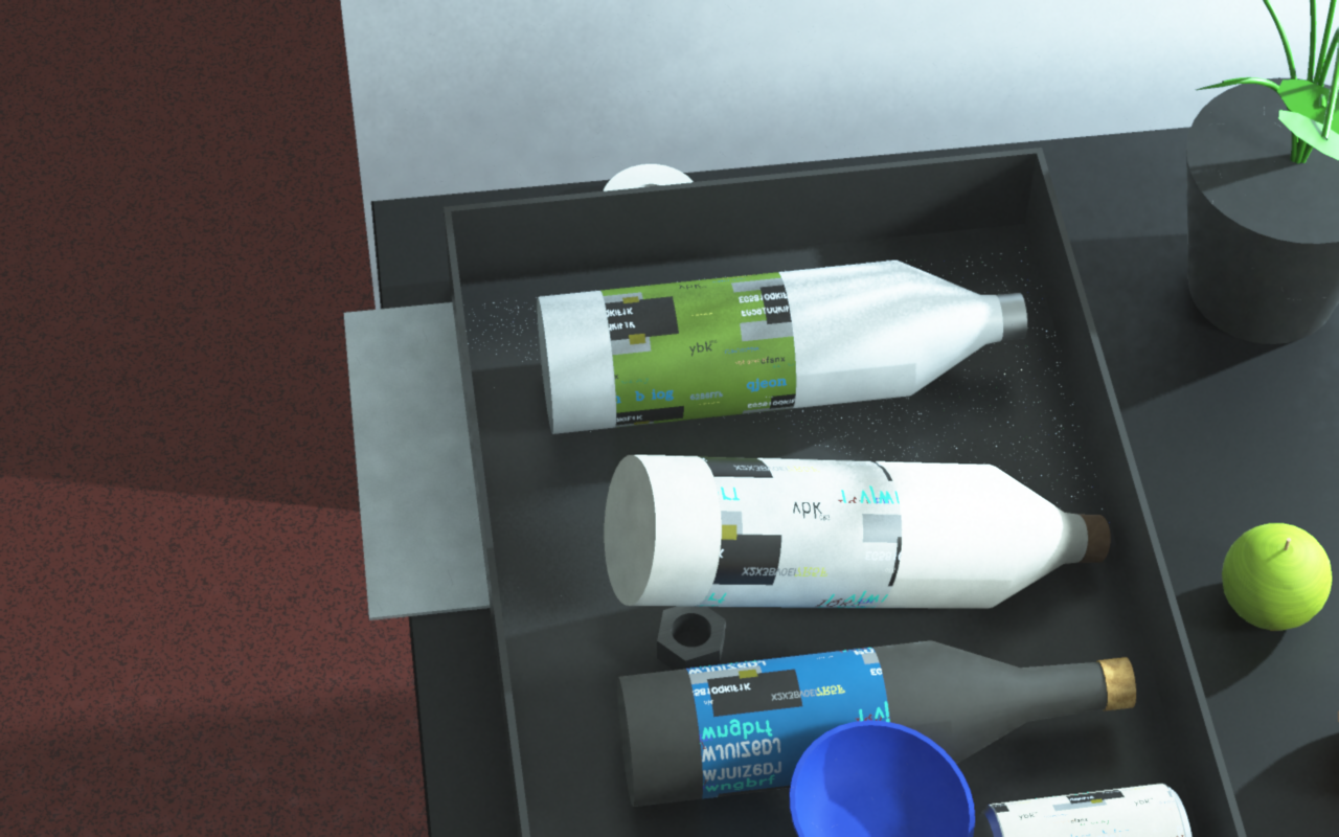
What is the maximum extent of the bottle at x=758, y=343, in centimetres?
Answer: Estimated 32 cm.
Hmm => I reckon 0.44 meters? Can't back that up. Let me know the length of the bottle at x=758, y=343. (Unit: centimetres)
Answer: That's around 32 cm.
